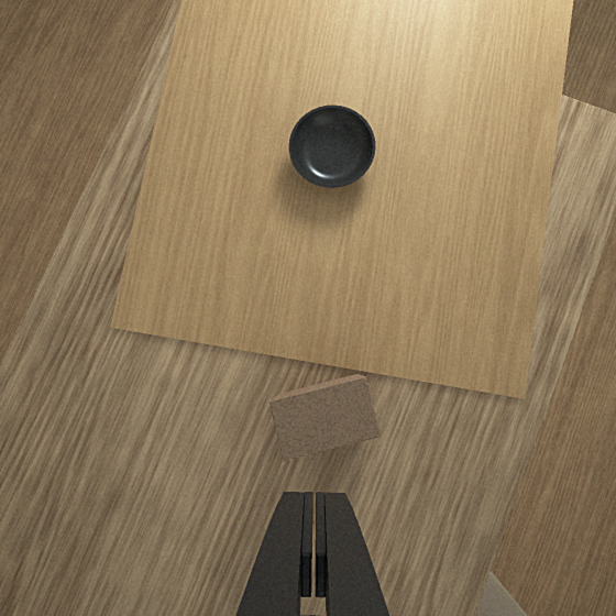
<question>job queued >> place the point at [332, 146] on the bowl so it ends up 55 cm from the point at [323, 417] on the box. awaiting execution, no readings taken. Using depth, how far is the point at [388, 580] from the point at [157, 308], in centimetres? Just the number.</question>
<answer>35</answer>
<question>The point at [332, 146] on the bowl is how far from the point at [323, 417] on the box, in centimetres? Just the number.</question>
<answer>28.4</answer>
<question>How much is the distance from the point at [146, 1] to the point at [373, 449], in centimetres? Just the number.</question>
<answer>162.1</answer>
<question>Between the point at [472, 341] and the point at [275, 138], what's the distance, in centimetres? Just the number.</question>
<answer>29.4</answer>
